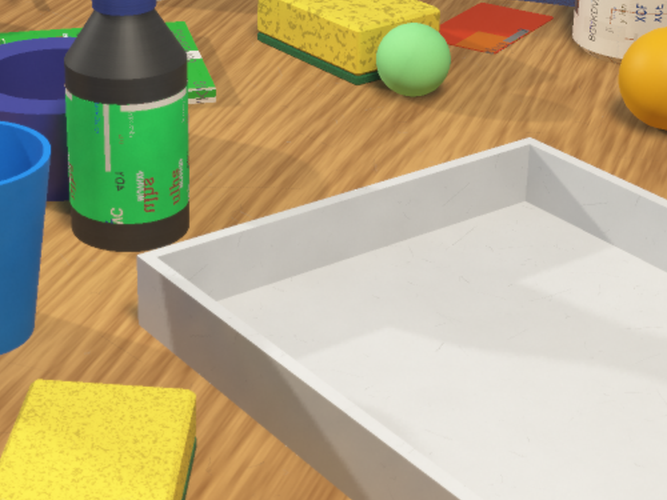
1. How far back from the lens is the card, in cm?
102.1 centimetres
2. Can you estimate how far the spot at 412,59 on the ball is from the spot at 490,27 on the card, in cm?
15.3 centimetres
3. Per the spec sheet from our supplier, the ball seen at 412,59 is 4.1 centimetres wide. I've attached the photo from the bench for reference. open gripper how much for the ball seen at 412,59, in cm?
4.1 centimetres
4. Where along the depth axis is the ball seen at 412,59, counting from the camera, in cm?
88.1 centimetres
